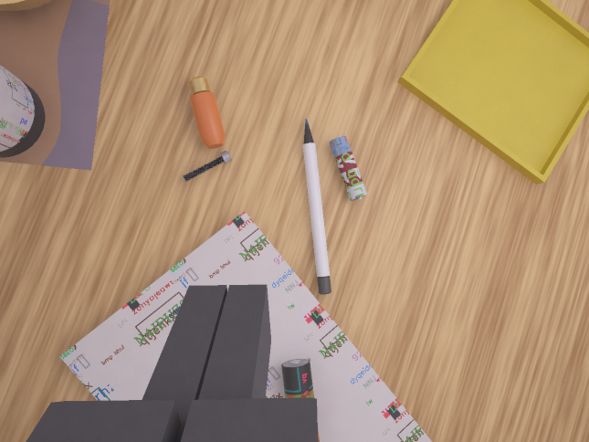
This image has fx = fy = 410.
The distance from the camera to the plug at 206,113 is 30.5 cm.
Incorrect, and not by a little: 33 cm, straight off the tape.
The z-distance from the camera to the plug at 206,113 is 33 cm.
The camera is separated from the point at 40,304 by 32.8 cm.
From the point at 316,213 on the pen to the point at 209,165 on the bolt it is 9.7 cm.
